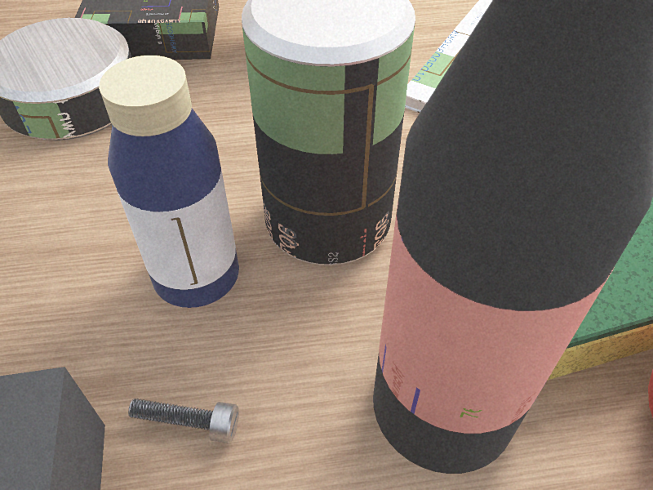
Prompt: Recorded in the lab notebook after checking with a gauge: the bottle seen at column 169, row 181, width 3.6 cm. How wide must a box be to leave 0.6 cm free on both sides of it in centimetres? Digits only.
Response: 4.8

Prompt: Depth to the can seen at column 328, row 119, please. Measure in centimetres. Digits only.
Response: 19.9

